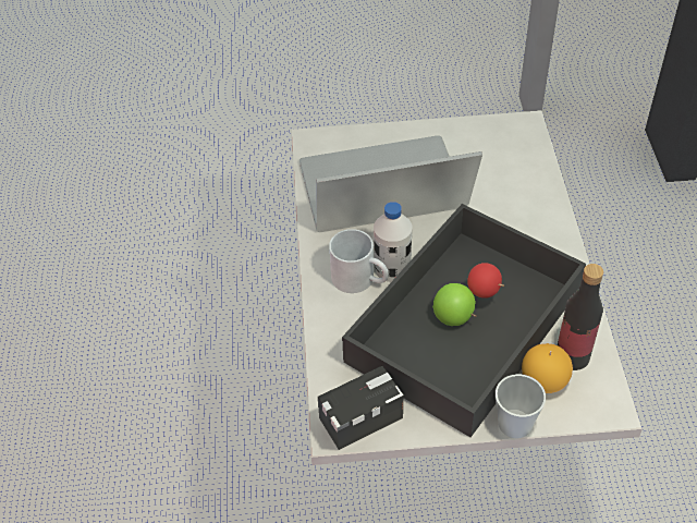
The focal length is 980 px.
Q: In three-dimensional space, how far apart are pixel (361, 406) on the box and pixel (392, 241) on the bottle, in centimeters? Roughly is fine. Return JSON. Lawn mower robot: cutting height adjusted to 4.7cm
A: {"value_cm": 32}
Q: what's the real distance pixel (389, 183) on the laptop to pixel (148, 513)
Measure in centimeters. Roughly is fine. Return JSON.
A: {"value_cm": 109}
